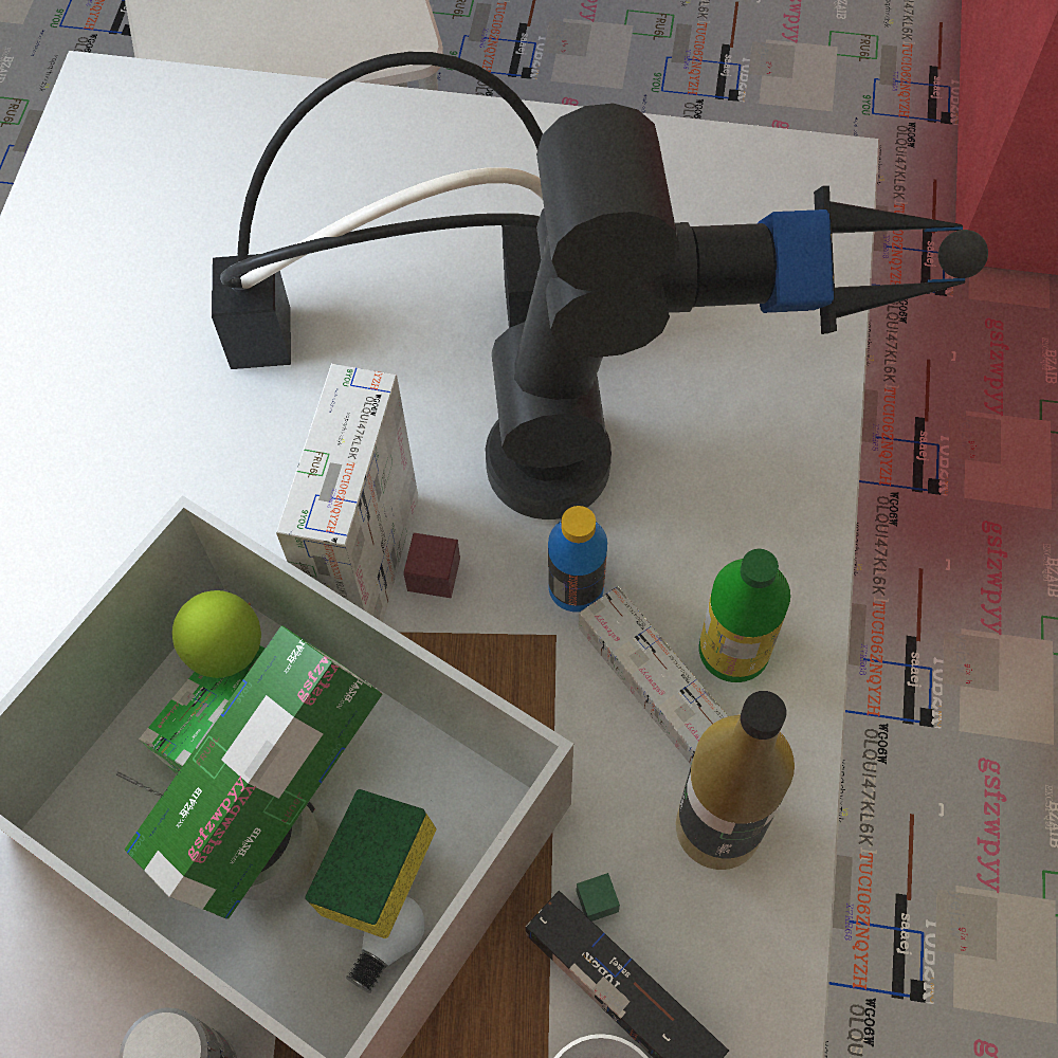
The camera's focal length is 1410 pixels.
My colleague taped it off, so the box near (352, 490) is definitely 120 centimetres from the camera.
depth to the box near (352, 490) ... 120 centimetres
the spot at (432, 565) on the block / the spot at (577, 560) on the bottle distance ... 15.6 centimetres
